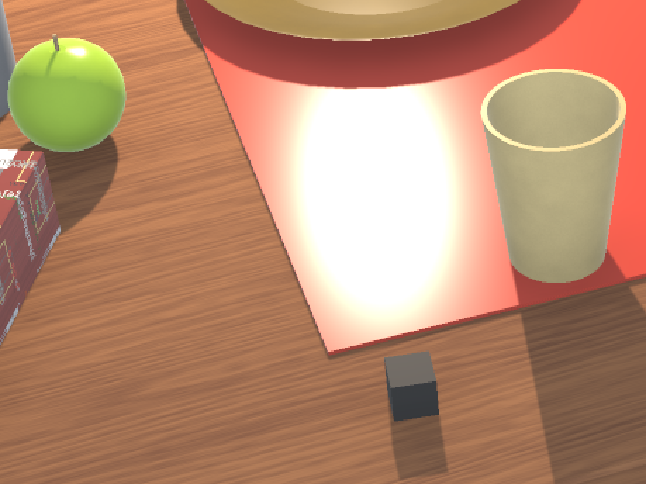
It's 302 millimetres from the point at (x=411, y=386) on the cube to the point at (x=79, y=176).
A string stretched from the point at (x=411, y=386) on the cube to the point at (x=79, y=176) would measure 302 millimetres.
